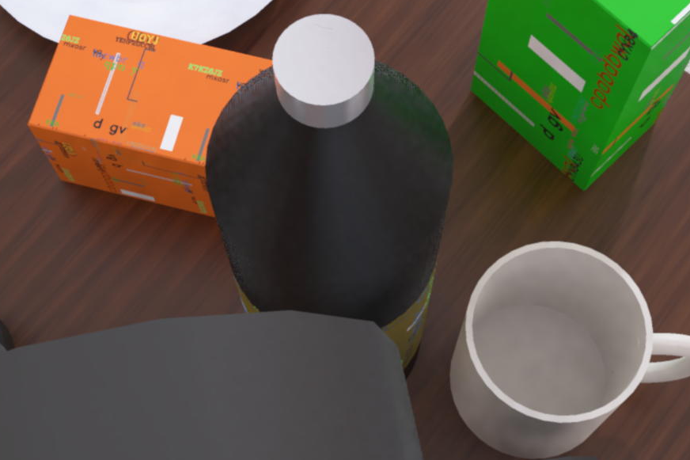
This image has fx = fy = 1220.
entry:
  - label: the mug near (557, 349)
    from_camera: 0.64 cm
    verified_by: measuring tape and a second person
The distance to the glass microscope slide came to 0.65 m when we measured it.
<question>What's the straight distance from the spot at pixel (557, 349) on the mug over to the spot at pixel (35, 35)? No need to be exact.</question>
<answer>They're about 0.35 m apart.</answer>
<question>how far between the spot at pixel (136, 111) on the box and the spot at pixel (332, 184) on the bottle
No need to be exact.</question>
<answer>About 0.25 m, straight-line.</answer>
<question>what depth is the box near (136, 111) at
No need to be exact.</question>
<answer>It's 0.61 m away.</answer>
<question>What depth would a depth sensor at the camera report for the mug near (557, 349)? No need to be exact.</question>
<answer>0.64 cm can't be right. It looks like about 0.64 m.</answer>
